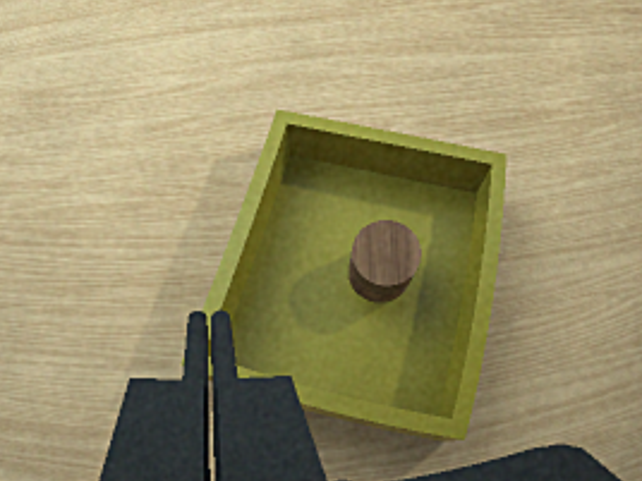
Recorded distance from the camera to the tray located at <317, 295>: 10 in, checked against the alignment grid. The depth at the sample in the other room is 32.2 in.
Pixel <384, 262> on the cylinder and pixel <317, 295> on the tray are 1.6 in apart.
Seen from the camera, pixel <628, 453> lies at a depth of 8.7 in.
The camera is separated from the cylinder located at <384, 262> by 9.1 in.
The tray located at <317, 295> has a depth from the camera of 10 in.
